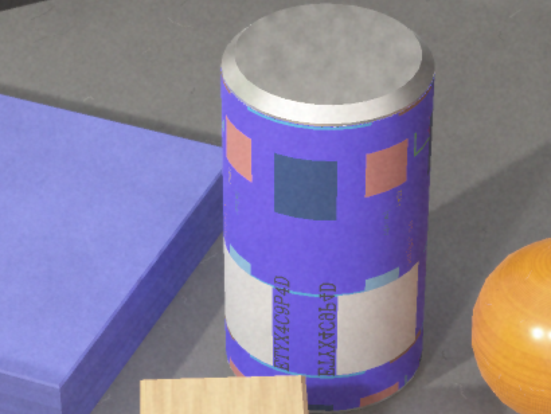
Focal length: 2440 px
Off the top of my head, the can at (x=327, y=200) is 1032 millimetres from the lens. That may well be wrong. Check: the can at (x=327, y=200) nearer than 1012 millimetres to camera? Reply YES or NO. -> YES
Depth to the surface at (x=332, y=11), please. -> 772 millimetres
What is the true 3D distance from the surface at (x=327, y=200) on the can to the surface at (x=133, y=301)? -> 99 millimetres
